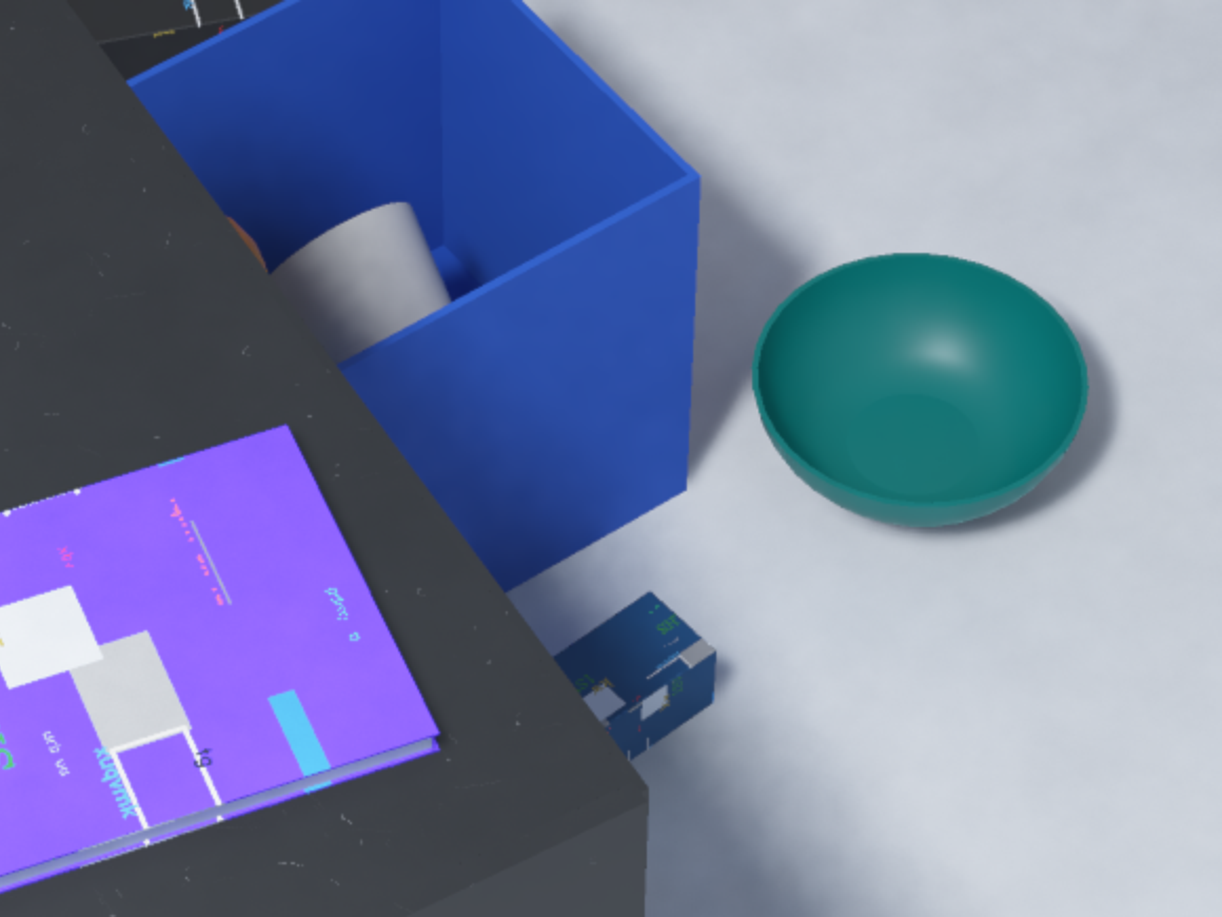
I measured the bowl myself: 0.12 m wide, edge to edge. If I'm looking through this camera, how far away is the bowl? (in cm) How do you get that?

Physical size ≈ 12.0 cm (as stated)
Edge pixels: (753, 389), (1088, 389)
Size in the image = 1088 - 753 = 335 px
Focal length ≈ 4970 px
Distance from the camera = focal length · physical size / size in the image = 4970 · 12.0 / 335 = 178.0 cm
